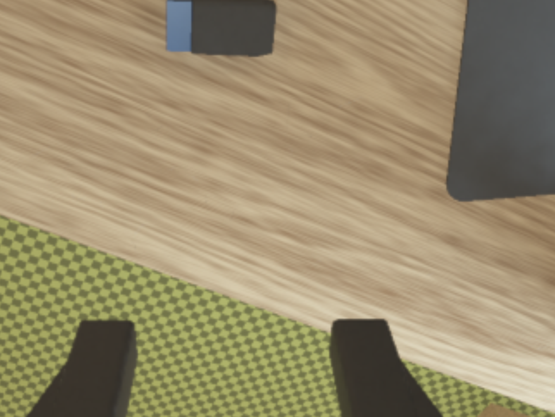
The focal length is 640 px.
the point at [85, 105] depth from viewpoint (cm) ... 28.7
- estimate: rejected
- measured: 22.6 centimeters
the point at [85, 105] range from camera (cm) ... 22.6
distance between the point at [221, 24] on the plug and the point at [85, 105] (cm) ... 6
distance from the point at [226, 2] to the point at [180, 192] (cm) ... 7.7
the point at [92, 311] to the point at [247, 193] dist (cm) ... 88.8
